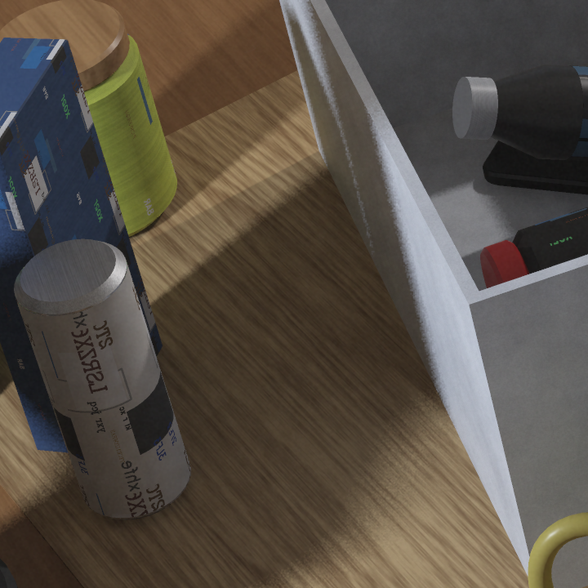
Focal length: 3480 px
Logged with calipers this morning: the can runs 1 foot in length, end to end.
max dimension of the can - 1 foot
